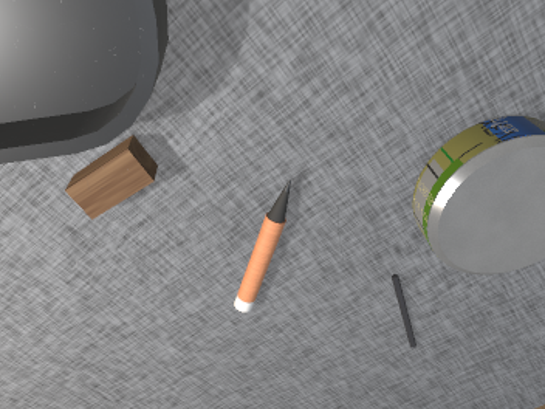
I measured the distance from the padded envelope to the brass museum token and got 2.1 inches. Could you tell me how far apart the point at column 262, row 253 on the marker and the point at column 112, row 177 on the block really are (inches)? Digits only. 3.9
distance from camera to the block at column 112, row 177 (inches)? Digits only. 9.9
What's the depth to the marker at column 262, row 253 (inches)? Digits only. 11.6
